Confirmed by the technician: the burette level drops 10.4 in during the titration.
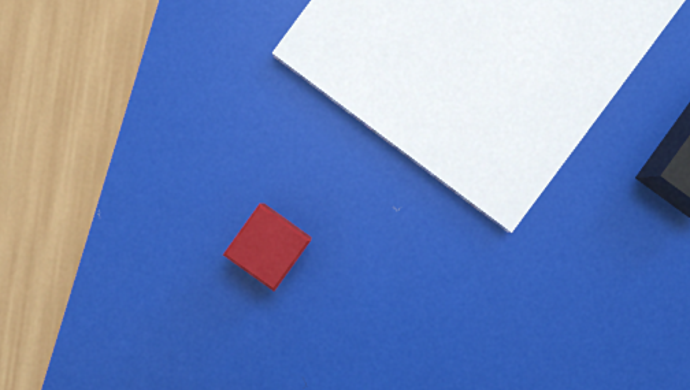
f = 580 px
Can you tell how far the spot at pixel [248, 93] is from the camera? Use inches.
Depth: 8.4 in.

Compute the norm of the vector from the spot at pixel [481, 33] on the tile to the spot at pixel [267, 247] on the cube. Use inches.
Roughly 4.2 in.

